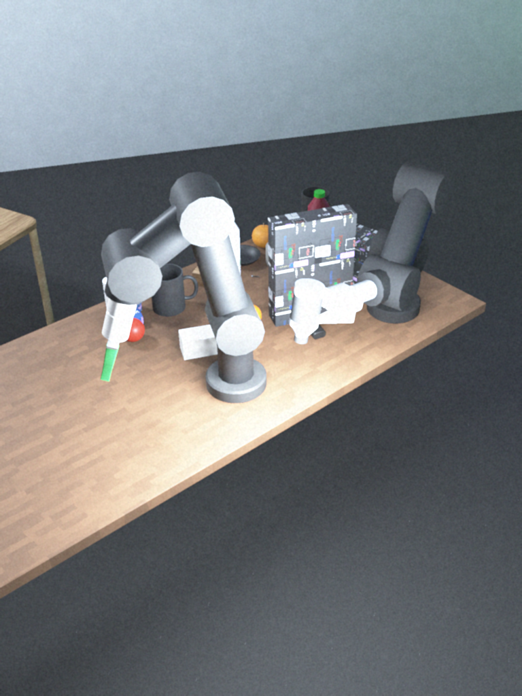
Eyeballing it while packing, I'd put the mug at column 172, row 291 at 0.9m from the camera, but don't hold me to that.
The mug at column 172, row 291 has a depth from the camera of 2.1m.
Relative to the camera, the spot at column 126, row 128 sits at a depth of 4.4m.
